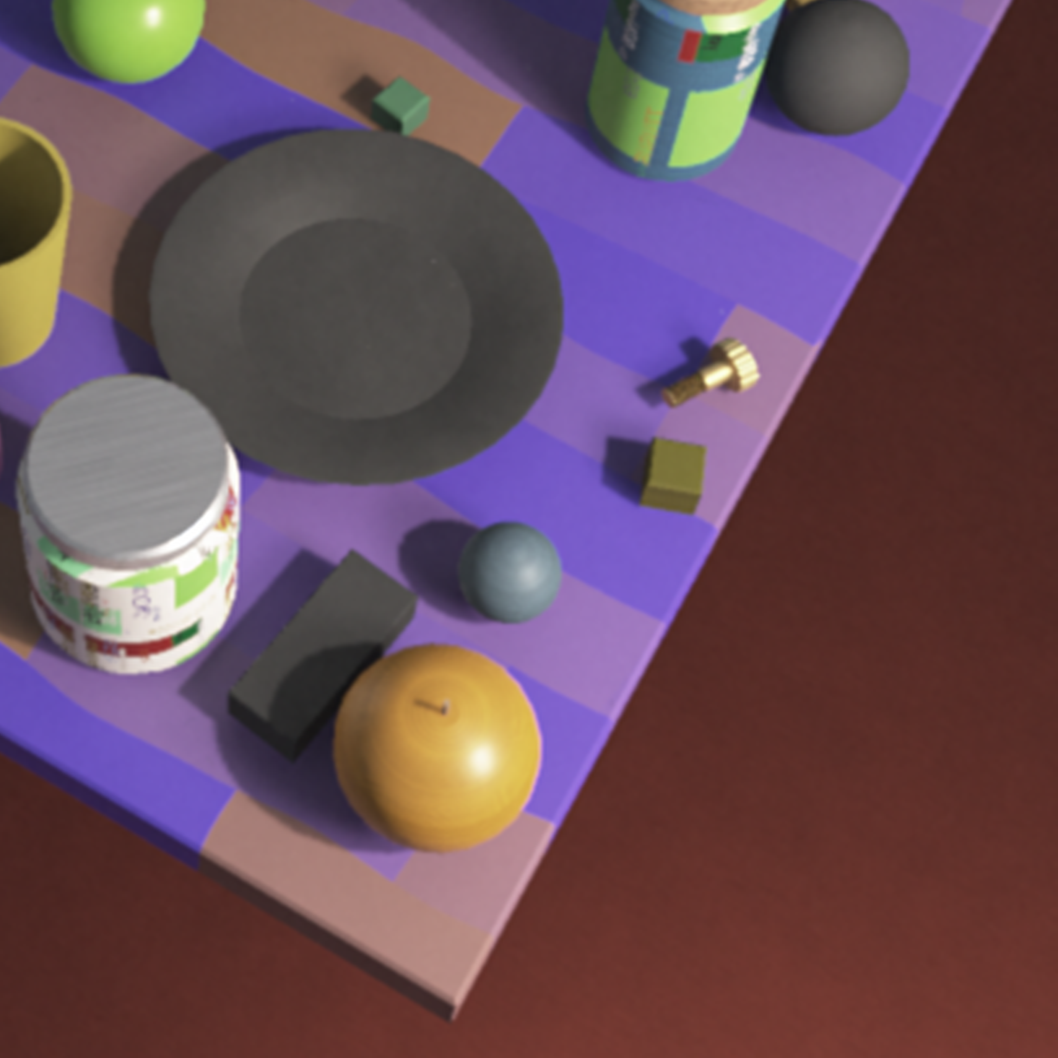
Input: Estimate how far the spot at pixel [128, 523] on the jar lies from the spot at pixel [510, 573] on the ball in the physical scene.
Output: That's roughly 17.1 cm.
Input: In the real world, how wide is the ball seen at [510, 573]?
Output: 4 cm
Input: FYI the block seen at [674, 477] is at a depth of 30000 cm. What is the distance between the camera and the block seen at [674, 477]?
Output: About 103.2 cm, going by the photo. Is 30000 cm a typo?
